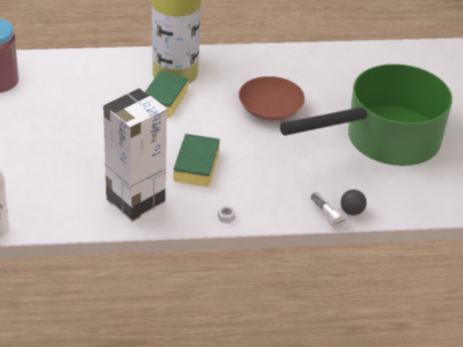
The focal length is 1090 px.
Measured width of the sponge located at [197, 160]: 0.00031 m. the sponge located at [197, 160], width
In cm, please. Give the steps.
0.00031 m can't be right, so I'll go by the picture.
Depth ≈ 182.9 cm
Opposite edges: (177, 157), (215, 163)
Size in pixels = √((215 - 177)² + (163 - 157)²) = 38 px
Real size = depth · size in pixels / focal length = 182.9 · 38 / 1090 = 6.4 cm
